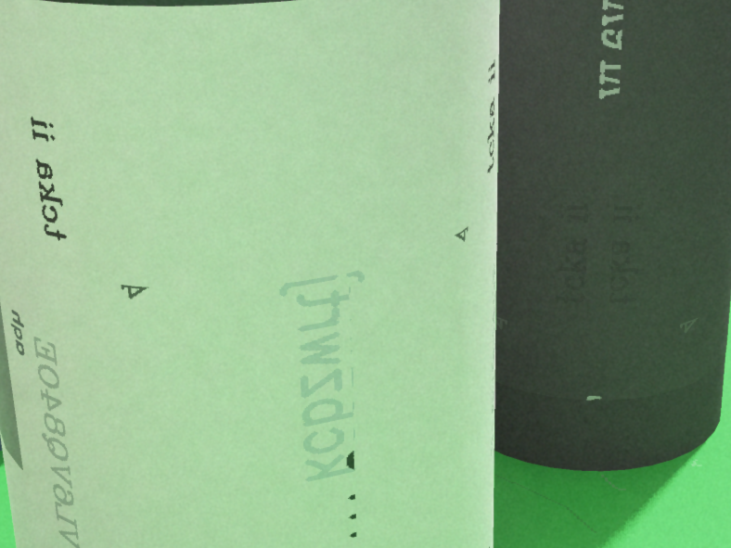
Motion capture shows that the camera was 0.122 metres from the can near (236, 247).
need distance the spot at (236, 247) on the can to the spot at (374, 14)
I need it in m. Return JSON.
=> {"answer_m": 0.023}
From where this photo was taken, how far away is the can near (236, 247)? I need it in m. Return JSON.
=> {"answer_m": 0.122}
